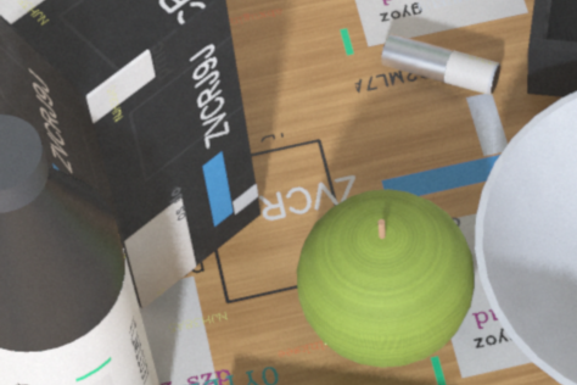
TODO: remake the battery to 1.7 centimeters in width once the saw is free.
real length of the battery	5.2 centimeters.
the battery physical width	1.4 centimeters.
